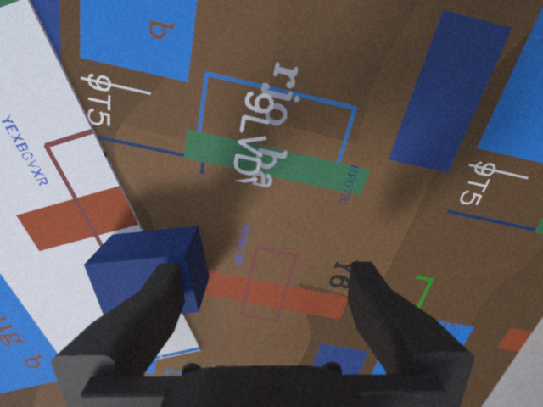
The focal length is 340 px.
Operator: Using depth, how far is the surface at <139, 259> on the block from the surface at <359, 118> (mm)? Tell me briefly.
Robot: It's about 107 millimetres.
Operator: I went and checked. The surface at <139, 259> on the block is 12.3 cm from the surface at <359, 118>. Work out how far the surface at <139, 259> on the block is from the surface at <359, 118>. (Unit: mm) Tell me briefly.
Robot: It's 123 millimetres, as stated.
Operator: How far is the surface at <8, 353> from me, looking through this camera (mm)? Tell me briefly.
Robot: The camera is 221 millimetres from the surface at <8, 353>.
